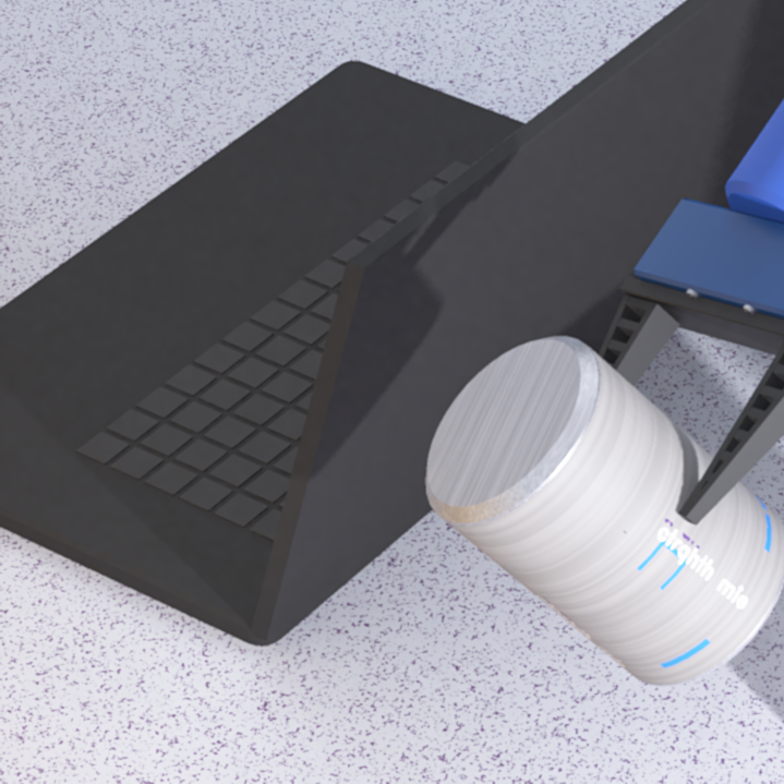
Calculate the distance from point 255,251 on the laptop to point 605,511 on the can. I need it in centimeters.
roughly 55 cm
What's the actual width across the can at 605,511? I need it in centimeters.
roughly 7 cm
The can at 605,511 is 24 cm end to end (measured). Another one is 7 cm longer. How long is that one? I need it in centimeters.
31 cm
